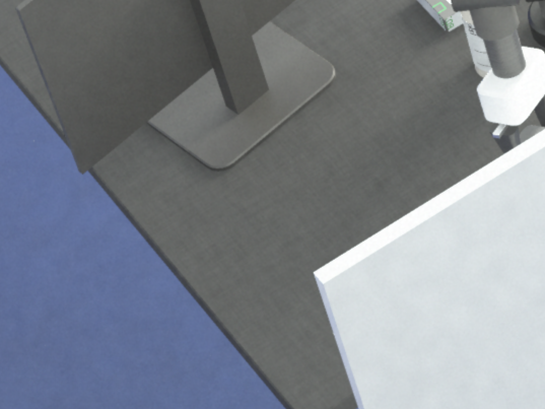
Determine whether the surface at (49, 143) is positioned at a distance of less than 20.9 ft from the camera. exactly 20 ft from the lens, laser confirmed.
yep

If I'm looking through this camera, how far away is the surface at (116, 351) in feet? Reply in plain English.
19.1 ft from the camera.

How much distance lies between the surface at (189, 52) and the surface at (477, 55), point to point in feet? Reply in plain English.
I get 1.1 ft.

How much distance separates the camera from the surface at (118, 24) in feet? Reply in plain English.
Depth: 15.7 ft.

